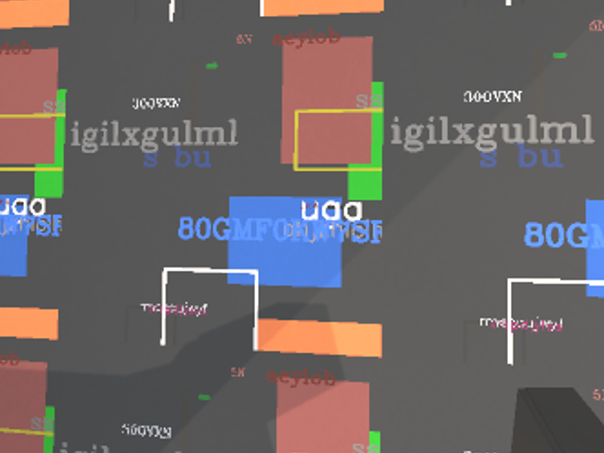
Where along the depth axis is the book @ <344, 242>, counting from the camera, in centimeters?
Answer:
around 14 cm
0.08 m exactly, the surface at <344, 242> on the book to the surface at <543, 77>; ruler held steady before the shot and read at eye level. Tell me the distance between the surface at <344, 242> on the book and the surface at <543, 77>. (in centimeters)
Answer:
8 cm
